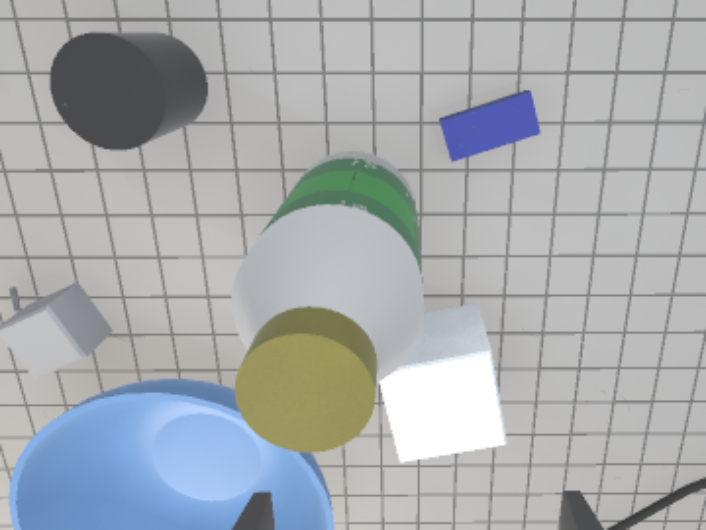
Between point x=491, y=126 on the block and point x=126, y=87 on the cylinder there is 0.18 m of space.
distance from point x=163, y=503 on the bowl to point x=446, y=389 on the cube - 0.242 m
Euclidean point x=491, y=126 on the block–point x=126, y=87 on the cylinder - 0.18 m
